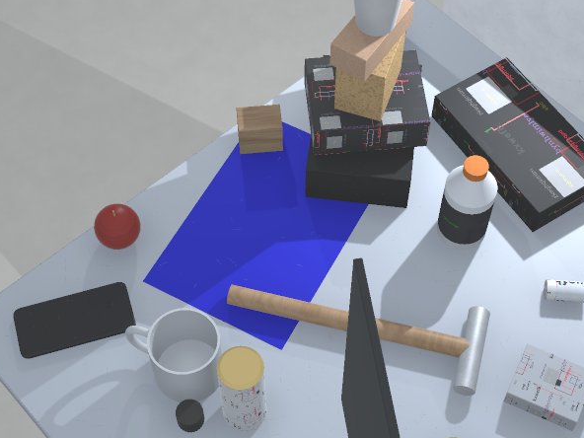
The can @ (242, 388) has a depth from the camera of 126 centimetres.
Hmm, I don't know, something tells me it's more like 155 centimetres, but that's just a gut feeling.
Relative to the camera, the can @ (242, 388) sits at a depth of 126 centimetres.
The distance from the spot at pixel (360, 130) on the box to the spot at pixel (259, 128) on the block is 15 centimetres.
